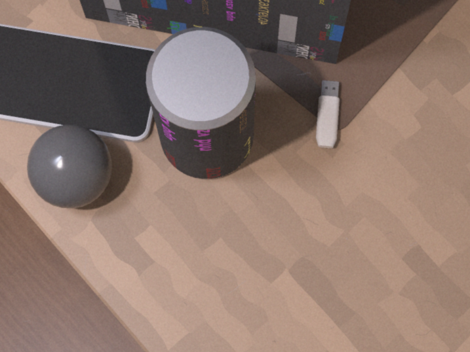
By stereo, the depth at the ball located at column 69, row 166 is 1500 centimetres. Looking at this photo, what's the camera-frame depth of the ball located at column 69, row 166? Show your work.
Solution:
1500 centimetres can't be right, so I'll go by the picture.
Real size ≈ 5.5 cm
Edges: (27, 166), (111, 166)
Size in the image = 111 - 27 = 84 px
Focal length ≈ 1050 px
Depth = focal length · real size / size in the image = 1050 · 5.5 / 84 = 68.8 cm
